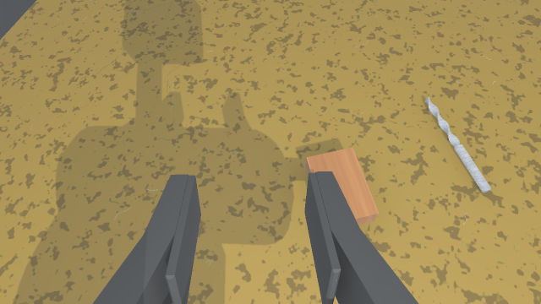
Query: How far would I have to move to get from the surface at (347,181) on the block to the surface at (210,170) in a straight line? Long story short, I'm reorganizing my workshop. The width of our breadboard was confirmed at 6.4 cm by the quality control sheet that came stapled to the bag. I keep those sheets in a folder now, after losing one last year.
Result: 8.7 cm.
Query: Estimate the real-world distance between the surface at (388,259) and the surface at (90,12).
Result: 31.8 cm.
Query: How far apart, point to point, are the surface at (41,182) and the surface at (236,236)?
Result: 13.6 cm.
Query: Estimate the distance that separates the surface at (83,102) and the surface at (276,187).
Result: 16.2 cm.
